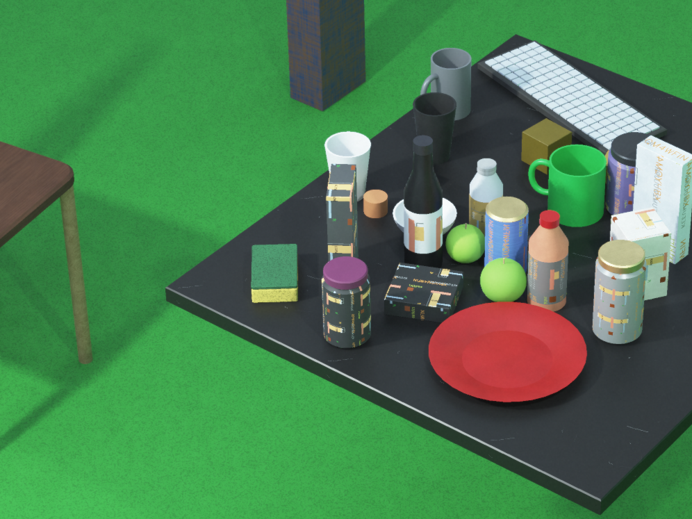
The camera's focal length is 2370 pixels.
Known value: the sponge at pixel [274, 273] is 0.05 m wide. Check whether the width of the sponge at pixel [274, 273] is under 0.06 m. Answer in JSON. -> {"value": true}
